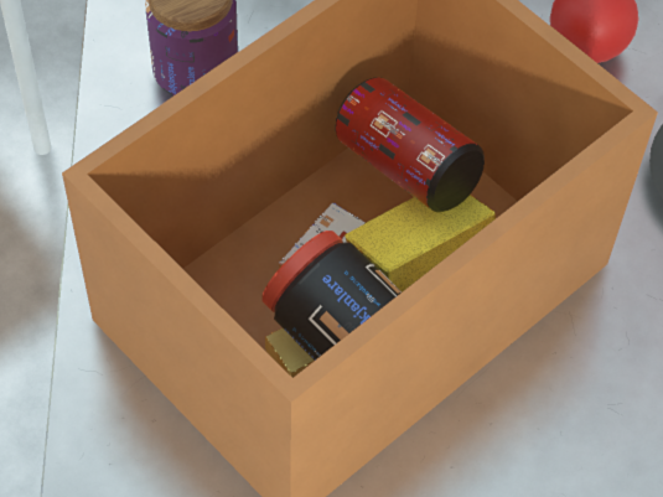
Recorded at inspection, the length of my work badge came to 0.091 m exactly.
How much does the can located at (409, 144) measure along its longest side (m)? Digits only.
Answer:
0.13
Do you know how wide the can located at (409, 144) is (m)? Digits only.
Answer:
0.06
